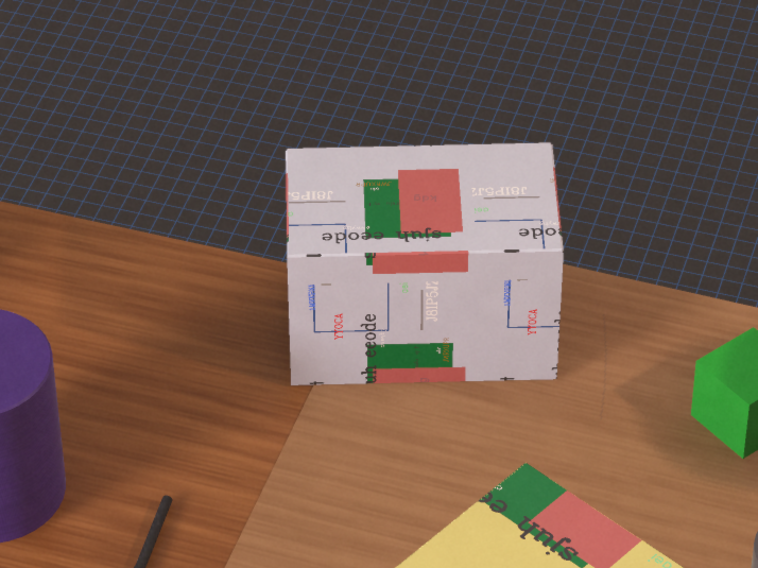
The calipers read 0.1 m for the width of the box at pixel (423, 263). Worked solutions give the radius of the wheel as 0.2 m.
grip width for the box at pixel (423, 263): 0.1 m
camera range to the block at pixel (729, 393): 1.1 m
